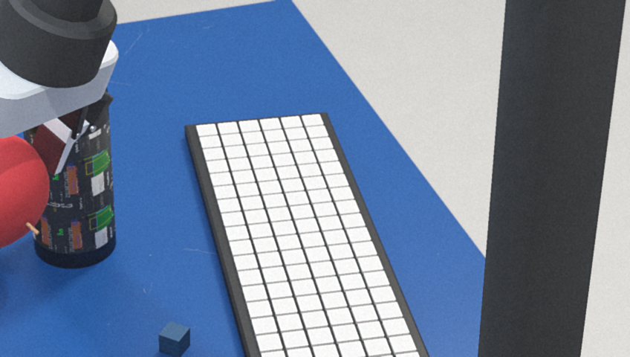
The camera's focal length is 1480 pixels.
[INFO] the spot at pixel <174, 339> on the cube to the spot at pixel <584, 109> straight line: 0.57m.
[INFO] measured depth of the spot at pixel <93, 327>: 1.11m.
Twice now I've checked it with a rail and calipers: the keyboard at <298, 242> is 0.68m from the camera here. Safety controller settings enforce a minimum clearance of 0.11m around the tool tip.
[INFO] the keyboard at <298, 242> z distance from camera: 0.68m.
